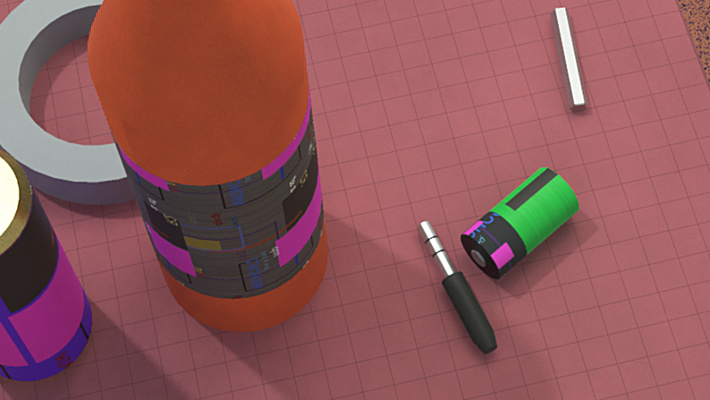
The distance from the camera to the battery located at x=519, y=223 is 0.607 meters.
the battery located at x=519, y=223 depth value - 0.607 meters
